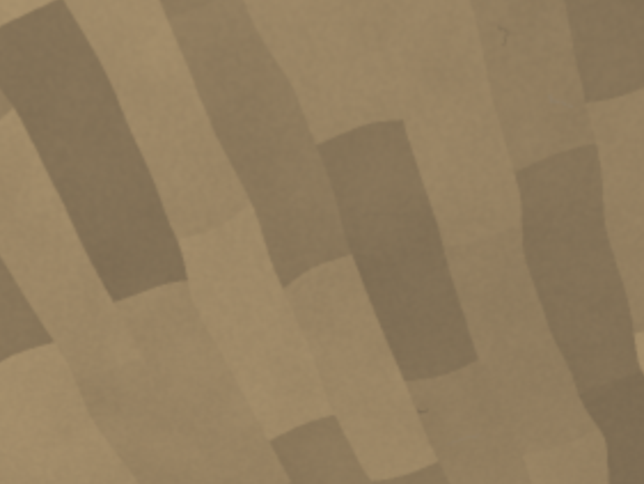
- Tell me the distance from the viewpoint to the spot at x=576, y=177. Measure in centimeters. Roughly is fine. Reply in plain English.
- 11 centimeters or so.
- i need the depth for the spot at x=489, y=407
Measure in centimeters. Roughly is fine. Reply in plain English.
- Looks like 12 centimeters.
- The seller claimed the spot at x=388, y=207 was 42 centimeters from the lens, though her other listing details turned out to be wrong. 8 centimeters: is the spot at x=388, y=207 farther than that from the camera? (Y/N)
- Y
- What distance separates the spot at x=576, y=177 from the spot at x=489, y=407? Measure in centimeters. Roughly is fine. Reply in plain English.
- It comes to 4 centimeters.
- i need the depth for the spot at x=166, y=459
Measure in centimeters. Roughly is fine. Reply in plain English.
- About 12 centimeters from the camera.
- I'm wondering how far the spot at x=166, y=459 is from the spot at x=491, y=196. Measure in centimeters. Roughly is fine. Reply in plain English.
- About 6 centimeters, straight-line.
